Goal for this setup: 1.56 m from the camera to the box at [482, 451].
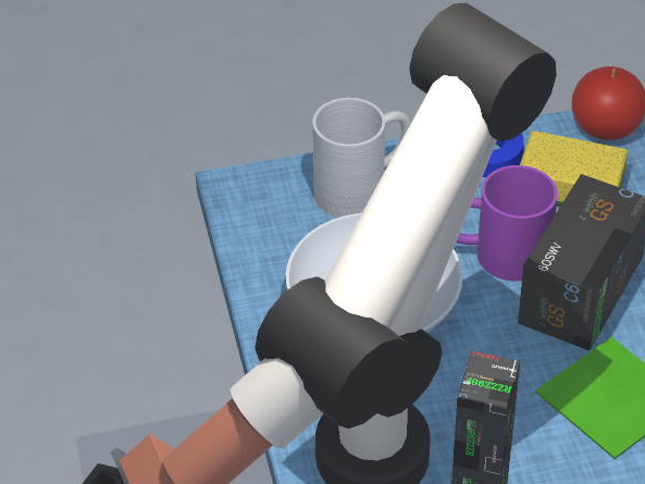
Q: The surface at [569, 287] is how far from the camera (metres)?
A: Close to 1.53 m.
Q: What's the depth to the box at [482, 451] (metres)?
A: That's 1.33 m.
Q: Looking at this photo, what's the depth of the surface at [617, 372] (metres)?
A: About 1.56 m from the camera.
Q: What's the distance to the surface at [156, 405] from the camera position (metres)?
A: It's roughly 2.71 m from the lens.
